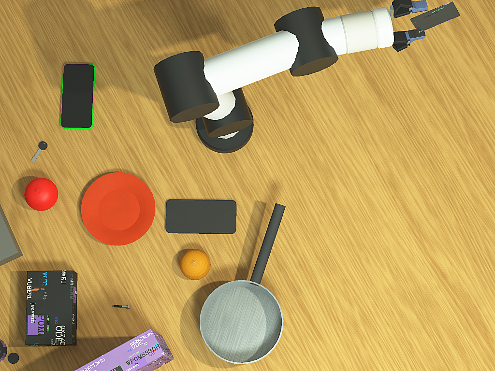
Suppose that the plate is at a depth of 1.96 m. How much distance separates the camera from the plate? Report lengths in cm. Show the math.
Depth ≈ 196.0 cm (from the question)
There's nothing to calculate: the depth is 196.0 cm.
